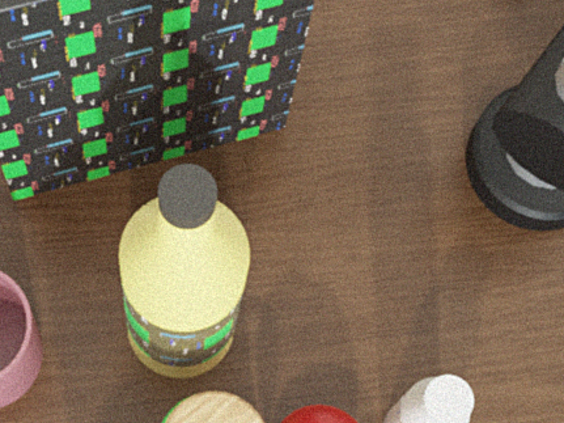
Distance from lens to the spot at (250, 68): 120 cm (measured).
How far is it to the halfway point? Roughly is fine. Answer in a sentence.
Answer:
Going by the figure you gave, it's 60 cm.
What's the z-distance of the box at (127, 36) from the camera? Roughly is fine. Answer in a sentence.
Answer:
That's 106 cm.
